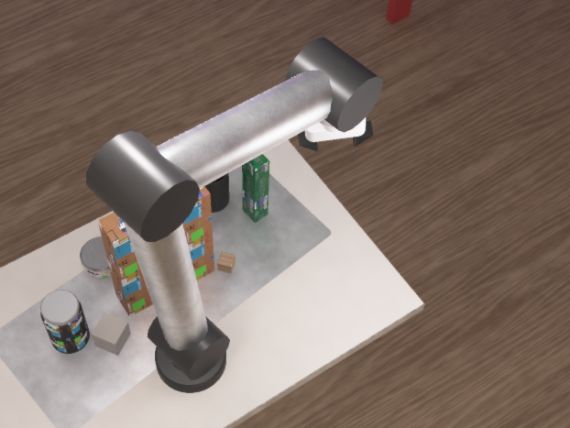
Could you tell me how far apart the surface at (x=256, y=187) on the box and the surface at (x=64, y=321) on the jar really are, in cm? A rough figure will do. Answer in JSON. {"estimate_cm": 47}
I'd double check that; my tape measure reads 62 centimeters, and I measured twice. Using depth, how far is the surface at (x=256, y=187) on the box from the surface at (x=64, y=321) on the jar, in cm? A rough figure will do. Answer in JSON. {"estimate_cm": 62}
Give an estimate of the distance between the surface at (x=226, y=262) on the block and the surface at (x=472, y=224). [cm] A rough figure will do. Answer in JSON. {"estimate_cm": 173}
